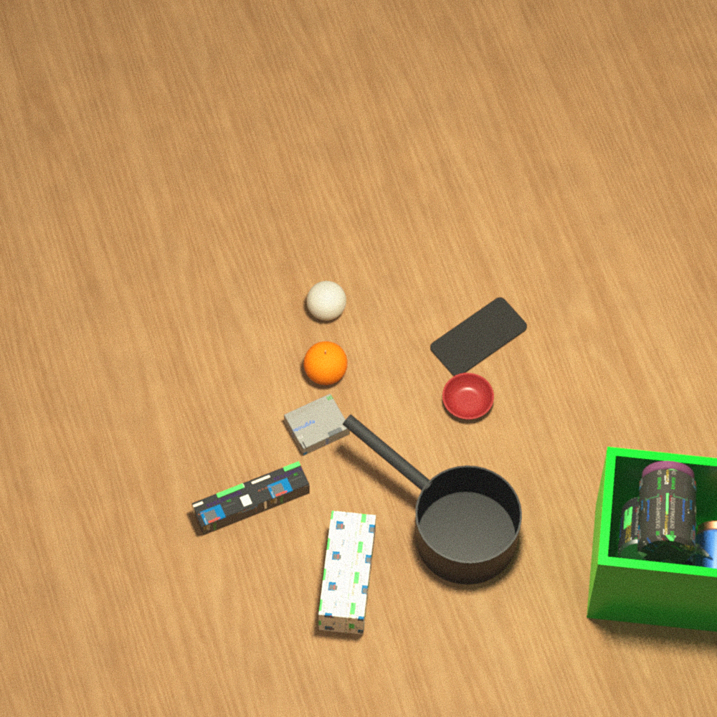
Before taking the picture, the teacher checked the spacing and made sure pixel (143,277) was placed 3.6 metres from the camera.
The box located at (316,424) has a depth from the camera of 3.5 metres.
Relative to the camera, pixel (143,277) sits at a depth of 3.6 metres.
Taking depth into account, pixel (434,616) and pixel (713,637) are 0.3 metres apart.
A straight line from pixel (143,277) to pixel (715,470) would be 0.8 metres long.
